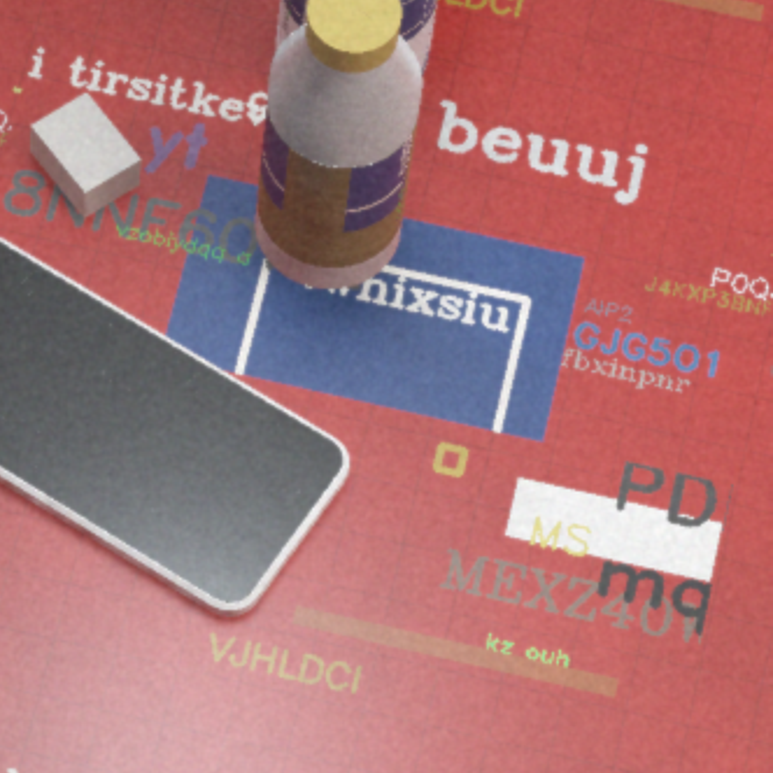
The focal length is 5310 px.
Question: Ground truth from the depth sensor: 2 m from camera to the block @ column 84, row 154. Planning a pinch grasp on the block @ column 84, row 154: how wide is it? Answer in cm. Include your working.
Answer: Depth ≈ 200.0 cm (your figure)
Opposite edges: (51, 113), (118, 196)
Span in pixels = √((118 - 51)² + (196 - 113)²) = 107 px
True span = depth × span in pixels / focal length = 200.0 × 107 / 5310 = 4.0 cm
